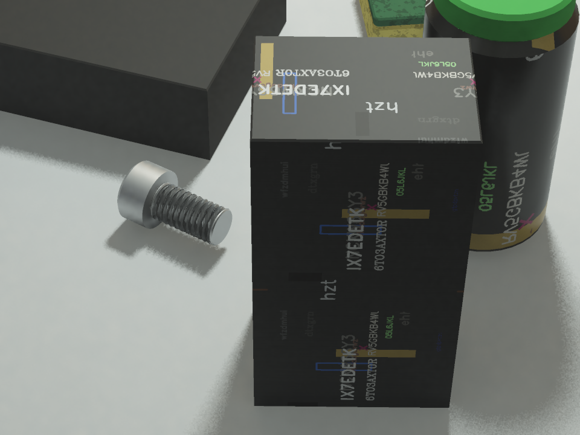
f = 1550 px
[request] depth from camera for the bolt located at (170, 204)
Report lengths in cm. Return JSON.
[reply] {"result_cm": 76}
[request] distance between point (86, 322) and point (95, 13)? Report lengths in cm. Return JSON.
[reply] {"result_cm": 18.1}
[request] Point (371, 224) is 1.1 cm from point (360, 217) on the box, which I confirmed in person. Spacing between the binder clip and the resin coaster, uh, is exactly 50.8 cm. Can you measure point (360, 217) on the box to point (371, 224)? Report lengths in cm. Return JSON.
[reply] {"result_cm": 1.1}
